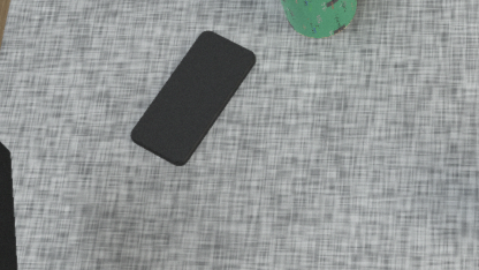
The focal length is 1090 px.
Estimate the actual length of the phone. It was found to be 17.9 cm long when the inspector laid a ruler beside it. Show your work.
Actual span = 17.9 cm (from the question)
Answer: 17.9 cm
